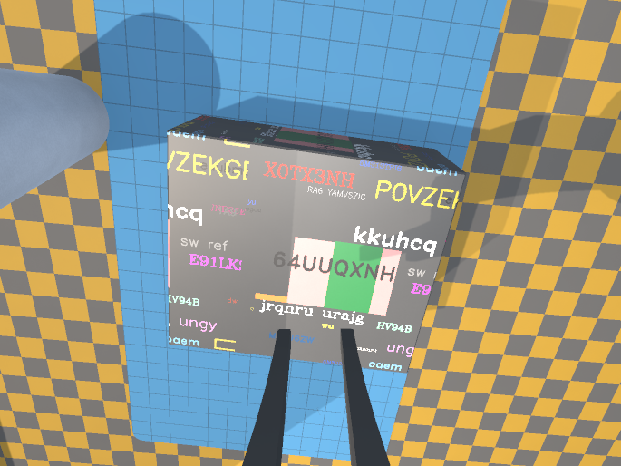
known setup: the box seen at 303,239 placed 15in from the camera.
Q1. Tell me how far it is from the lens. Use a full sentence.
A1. The camera sees the box seen at 303,239 at a depth of 15in.

